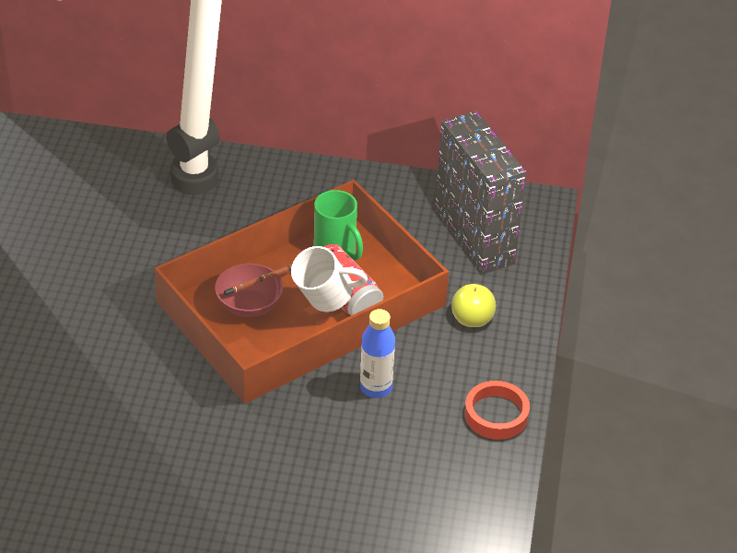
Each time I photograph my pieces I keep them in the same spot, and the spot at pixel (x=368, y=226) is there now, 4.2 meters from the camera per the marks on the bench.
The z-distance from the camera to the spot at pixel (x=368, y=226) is 4.2 meters.
